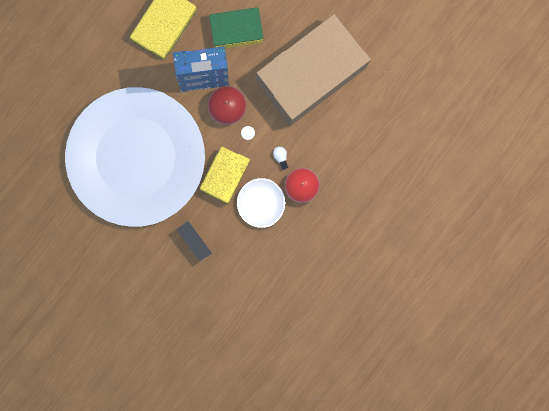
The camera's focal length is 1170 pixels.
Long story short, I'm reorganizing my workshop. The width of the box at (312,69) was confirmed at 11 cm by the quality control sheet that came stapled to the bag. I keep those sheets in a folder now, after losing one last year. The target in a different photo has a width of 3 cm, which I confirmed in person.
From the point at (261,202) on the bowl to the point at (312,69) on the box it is 26 cm.
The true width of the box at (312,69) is 11 cm.
